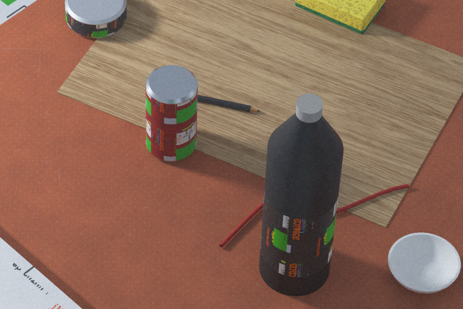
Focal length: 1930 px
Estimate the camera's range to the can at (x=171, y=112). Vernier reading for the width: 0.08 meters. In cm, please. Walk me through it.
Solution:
Physical size = 8.0 cm (from the question)
Opposite edges: (145, 113), (196, 113)
Size in the image = 196 - 145 = 51 px
Distance = focal length * physical size / size in the image = 1930 * 8.0 / 51 = 302.7 cm
